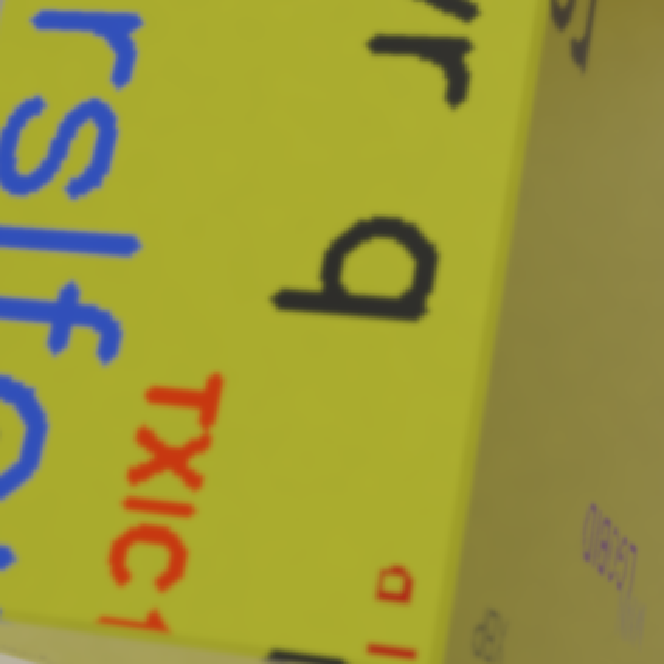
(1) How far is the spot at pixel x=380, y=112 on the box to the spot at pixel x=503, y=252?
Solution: About 0.016m.
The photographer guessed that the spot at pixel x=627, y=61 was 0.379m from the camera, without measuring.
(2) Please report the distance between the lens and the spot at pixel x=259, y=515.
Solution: About 0.147m.
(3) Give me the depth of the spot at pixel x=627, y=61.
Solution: About 0.181m.
